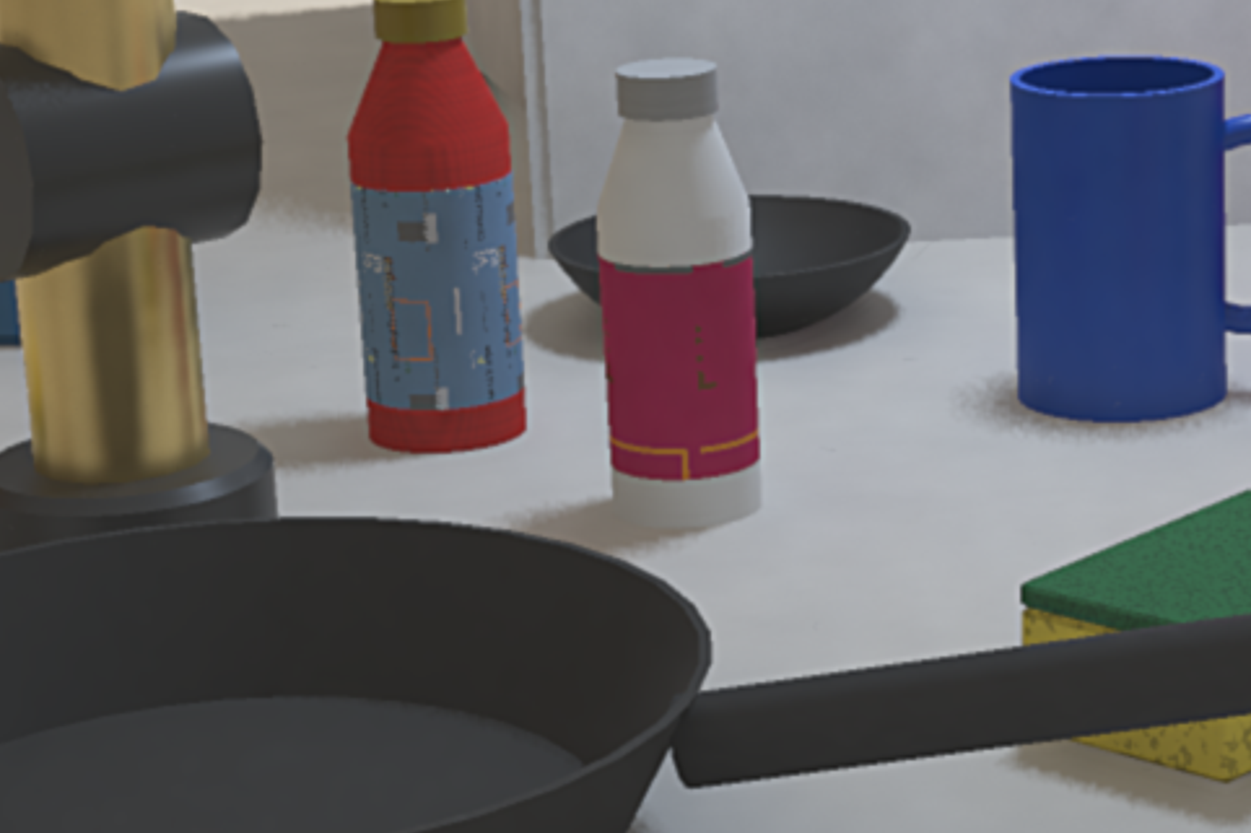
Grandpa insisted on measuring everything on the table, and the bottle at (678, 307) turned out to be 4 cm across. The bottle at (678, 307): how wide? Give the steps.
Actual size: about 4.0 cm (your figure)
No estimate is needed, so the answer is 4.0 cm.
